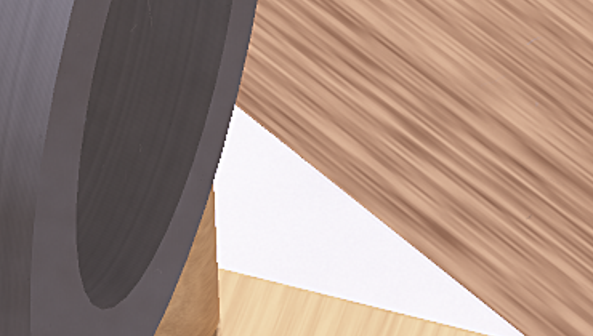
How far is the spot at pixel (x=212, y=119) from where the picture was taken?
The spot at pixel (x=212, y=119) sits about 509mm away.
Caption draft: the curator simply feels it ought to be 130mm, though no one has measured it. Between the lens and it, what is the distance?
About 509mm.
